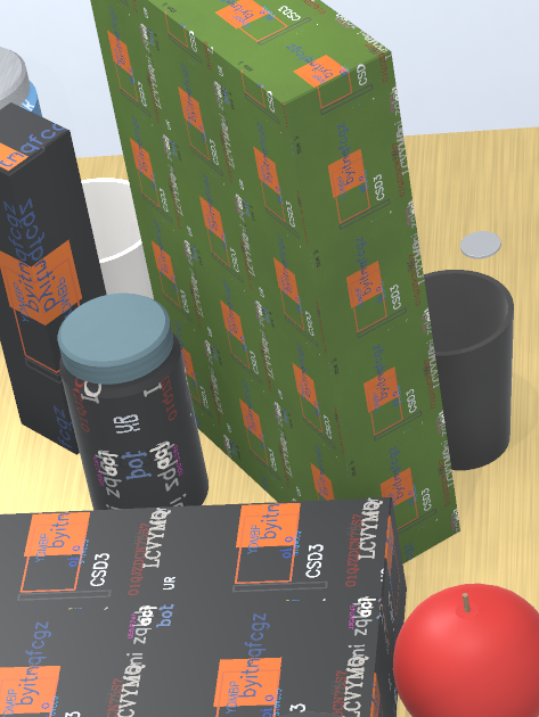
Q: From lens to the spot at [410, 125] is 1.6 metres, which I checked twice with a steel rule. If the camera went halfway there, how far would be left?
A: 0.8 metres
